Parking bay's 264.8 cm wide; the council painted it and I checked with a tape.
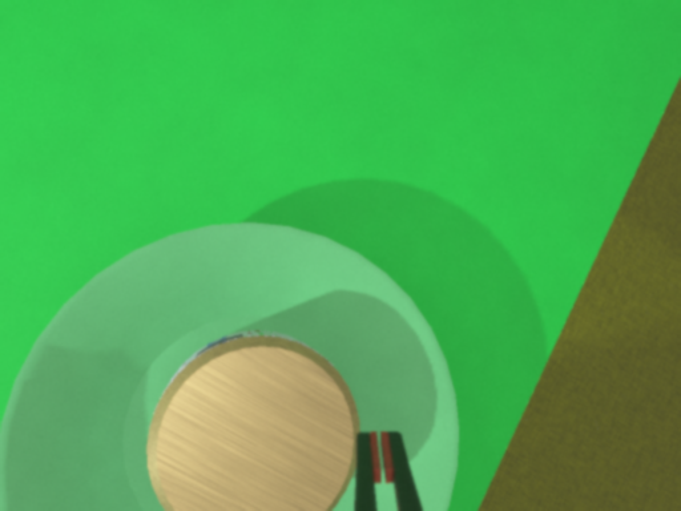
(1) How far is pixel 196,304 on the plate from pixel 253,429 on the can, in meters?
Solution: approx. 0.062 m
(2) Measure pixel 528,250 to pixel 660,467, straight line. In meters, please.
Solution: approx. 1.449 m
